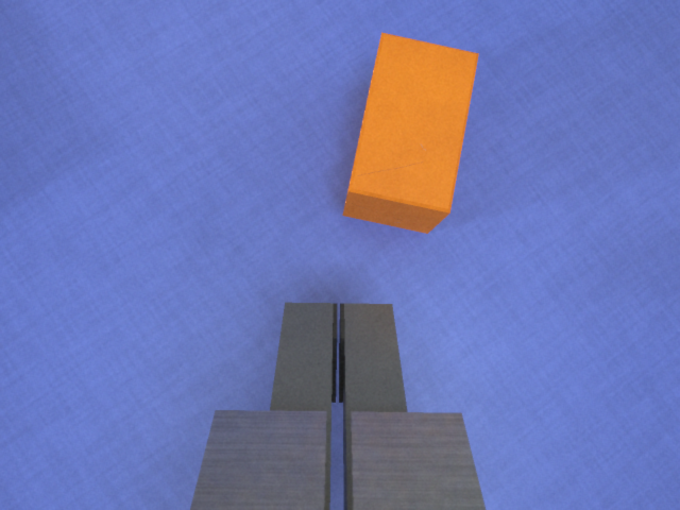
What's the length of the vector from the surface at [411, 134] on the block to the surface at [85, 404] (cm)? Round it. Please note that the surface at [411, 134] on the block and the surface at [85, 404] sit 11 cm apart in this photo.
11 cm
